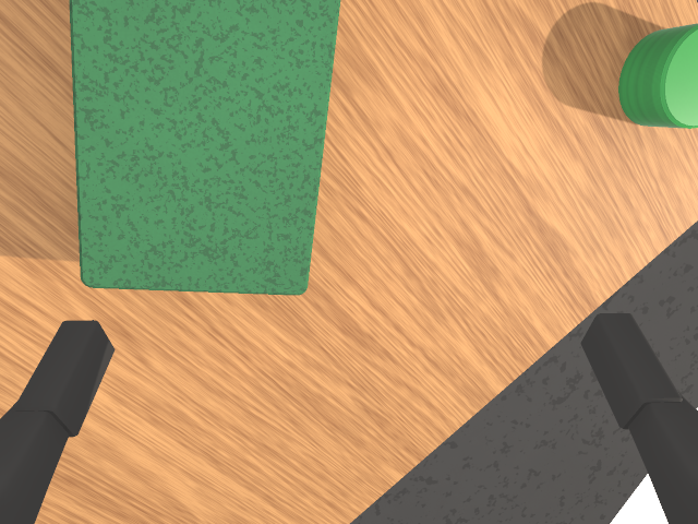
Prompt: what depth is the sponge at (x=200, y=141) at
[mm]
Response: 140 mm

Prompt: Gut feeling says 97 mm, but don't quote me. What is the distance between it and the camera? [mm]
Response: 140 mm

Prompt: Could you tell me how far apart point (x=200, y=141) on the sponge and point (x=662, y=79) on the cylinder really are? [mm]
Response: 171 mm

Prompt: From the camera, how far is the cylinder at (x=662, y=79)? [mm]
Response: 174 mm

